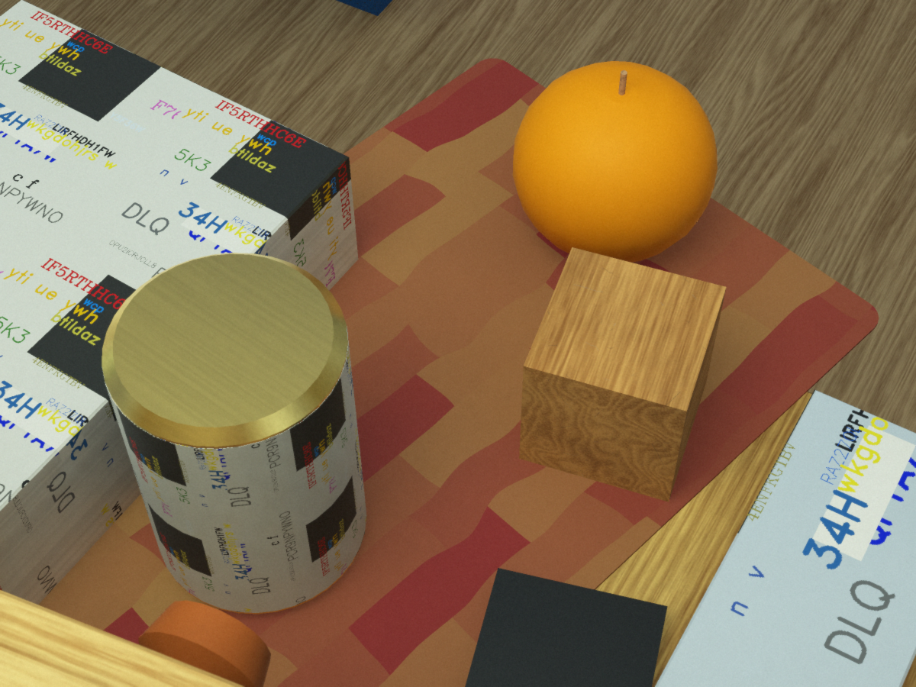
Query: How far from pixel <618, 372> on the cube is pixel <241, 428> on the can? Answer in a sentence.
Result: The Euclidean distance from pixel <241, 428> on the can to pixel <618, 372> on the cube measures 5.5 inches.
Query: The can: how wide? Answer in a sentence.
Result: The can has a width of 2.8 inches.
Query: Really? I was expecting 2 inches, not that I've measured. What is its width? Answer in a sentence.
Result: Width-wise, the can comes in at 2.8 inches.
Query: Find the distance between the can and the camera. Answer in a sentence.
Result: In camera coordinates, the can has a depth of 16.8 inches.
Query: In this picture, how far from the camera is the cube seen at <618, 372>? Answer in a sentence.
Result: The cube seen at <618, 372> sits 19.8 inches from the camera.
